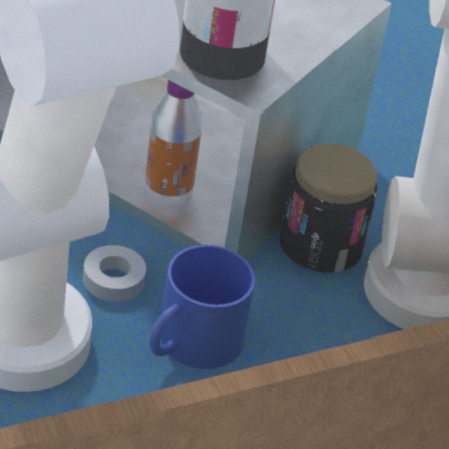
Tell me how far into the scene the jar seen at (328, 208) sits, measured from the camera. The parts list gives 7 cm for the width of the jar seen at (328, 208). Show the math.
Physical span ≈ 7.0 cm (as stated)
Opposite edges: (287, 200), (369, 216)
Span in the image = √((369 − 287)² + (216 − 200)²) = 84 px
Focal length ≈ 1470 px
Distance = focal length × physical span ÷ span in the image = 1470 × 7.0 ÷ 84 = 122.5 cm
